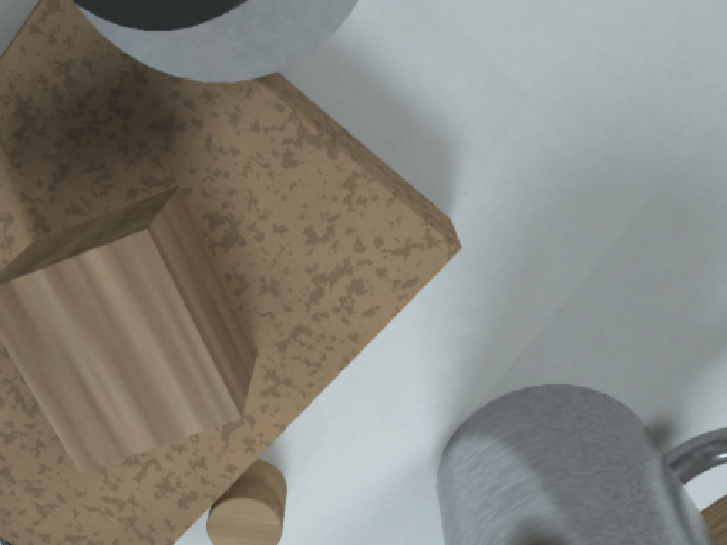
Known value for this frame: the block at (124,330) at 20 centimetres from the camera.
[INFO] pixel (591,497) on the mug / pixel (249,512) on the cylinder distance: 11.4 centimetres
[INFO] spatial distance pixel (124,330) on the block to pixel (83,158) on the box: 5.5 centimetres
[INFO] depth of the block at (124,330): 20 centimetres
